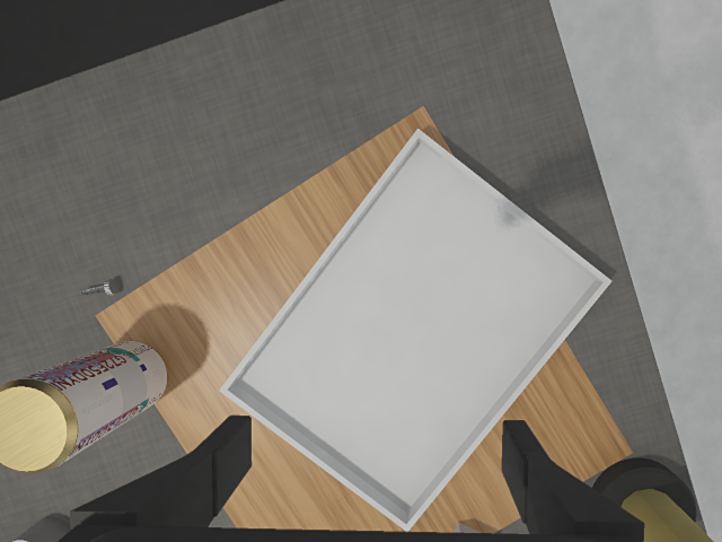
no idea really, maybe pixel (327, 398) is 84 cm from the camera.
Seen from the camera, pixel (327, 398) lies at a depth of 42.1 cm.
